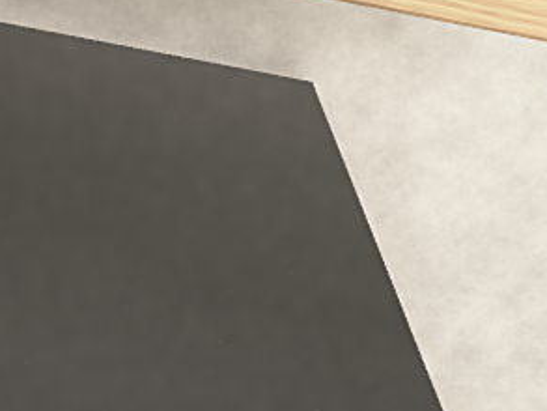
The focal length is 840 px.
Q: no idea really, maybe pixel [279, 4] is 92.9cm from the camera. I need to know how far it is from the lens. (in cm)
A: 122.5cm
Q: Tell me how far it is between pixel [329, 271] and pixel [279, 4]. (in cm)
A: 65.2cm
